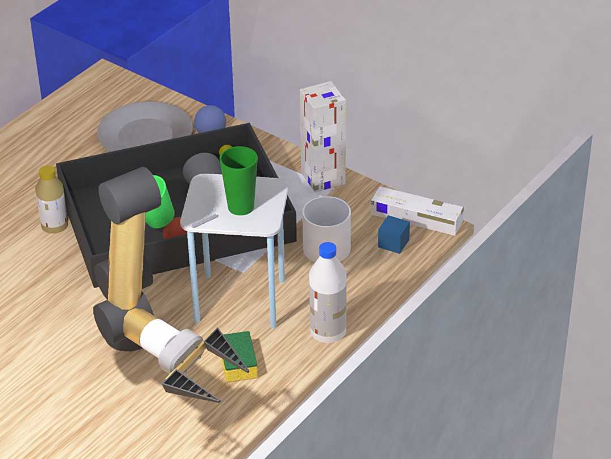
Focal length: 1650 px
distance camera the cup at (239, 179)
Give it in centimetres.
It's roughly 281 cm from the lens.

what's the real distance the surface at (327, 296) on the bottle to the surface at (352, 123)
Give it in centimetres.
approx 199 cm

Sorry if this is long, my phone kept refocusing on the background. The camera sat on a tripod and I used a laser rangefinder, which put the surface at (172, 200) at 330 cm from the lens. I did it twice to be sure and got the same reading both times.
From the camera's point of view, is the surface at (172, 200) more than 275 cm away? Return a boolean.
true

